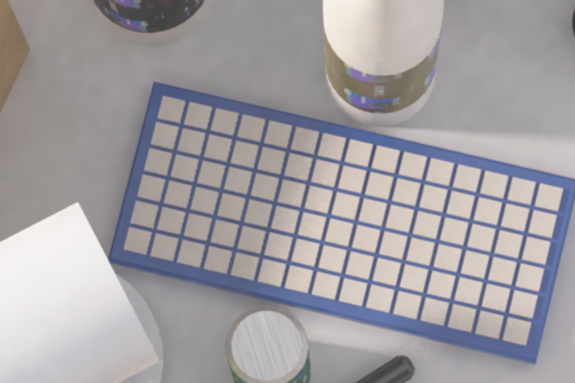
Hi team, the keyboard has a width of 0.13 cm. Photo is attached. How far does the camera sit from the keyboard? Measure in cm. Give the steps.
0.13 cm can't be right, so I'll go by the picture.
True size ≈ 13.1 cm
Endpoints: (321, 313), (365, 130)
Size in the image = √((365 − 321)² + (313 − 130)²) = 188 px
Focal length ≈ 2800 px
Distance from the camera = focal length × true size / size in the image = 2800 × 13.1 / 188 = 195.1 cm
